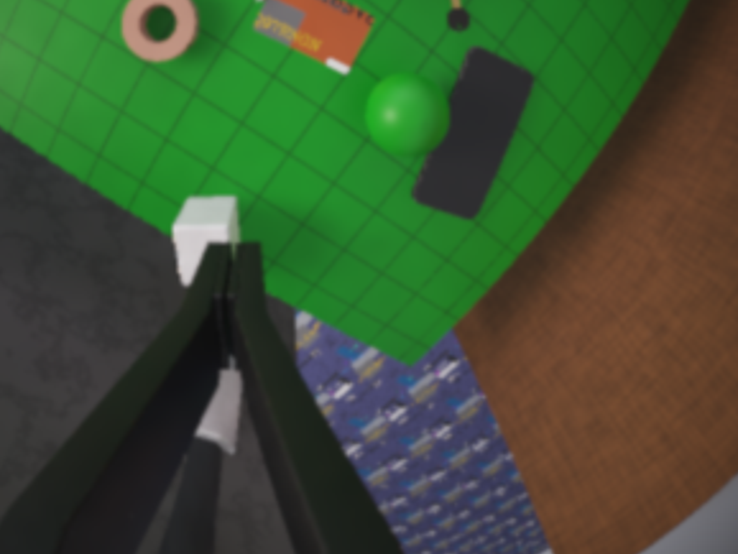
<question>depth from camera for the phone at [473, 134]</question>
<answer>364 millimeters</answer>
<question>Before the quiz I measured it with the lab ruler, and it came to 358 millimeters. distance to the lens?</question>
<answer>358 millimeters</answer>
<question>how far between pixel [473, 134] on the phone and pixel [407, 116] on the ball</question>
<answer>100 millimeters</answer>
